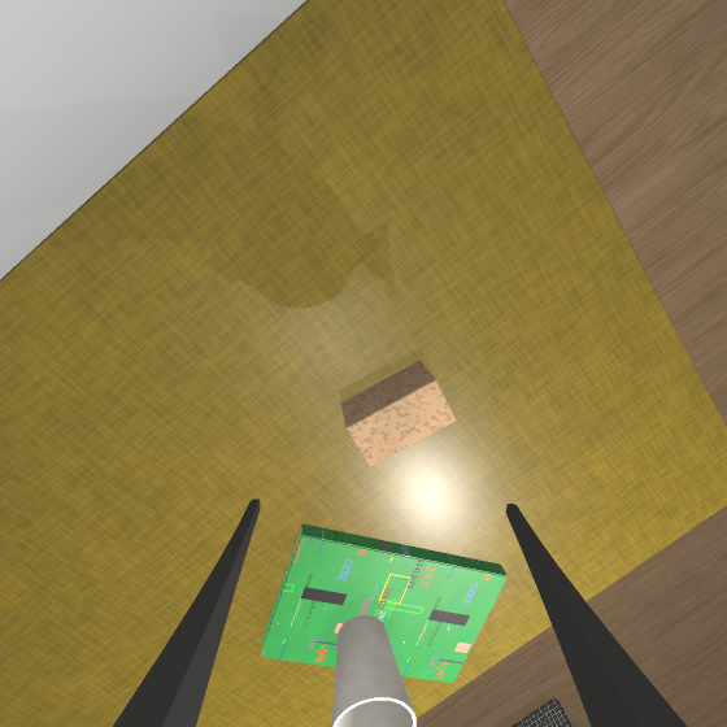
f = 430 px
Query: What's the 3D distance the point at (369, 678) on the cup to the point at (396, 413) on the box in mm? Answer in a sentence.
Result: Measured point to point, the point at (369, 678) on the cup and the point at (396, 413) on the box are 231 mm apart.
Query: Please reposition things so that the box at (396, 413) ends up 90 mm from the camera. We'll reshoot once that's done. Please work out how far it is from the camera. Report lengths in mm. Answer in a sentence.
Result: Measured from the camera, the box at (396, 413) is 332 mm away.
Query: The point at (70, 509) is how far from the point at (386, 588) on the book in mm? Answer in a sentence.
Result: Measured in 3D, the distance from the point at (386, 588) on the book to the point at (70, 509) is 300 mm.
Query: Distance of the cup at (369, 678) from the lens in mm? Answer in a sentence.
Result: Seen from the camera, the cup at (369, 678) lies at a depth of 363 mm.
